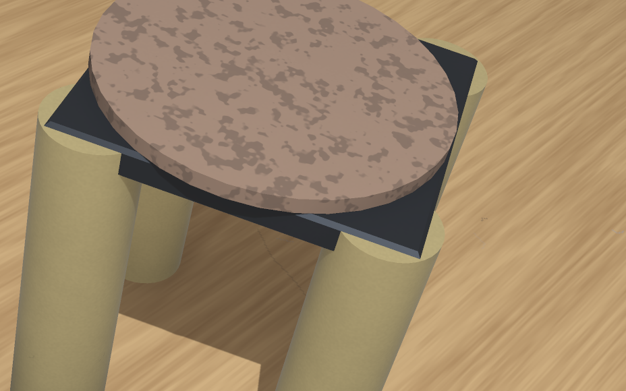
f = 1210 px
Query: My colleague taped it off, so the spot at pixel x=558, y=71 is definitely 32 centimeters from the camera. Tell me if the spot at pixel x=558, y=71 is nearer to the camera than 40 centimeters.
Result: Yes.
